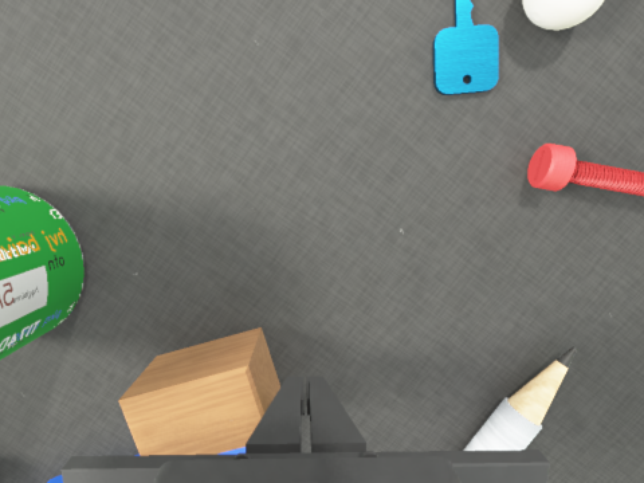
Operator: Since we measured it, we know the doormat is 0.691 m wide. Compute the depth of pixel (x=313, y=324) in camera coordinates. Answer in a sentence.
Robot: I'd estimate 0.198 m.
